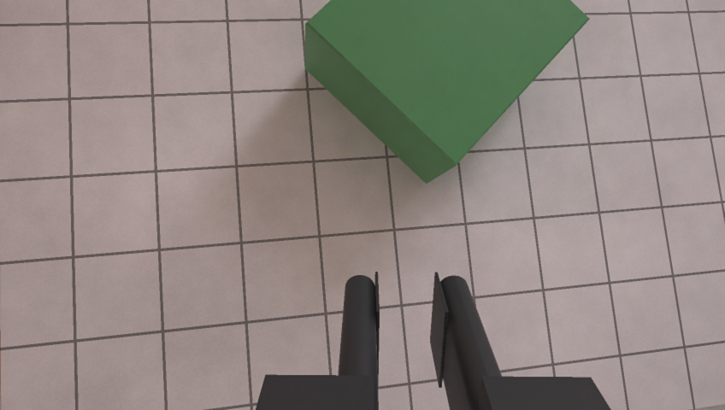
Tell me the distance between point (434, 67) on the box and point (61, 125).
15.6 cm

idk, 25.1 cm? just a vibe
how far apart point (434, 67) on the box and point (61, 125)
15.6 cm

